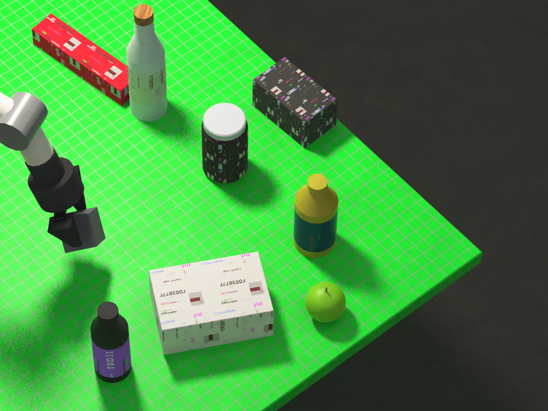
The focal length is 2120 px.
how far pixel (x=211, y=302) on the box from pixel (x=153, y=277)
about 0.1 m
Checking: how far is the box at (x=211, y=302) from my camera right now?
about 3.11 m
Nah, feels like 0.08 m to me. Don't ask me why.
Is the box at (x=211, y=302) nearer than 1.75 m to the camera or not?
no
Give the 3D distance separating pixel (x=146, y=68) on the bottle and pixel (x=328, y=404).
about 0.82 m
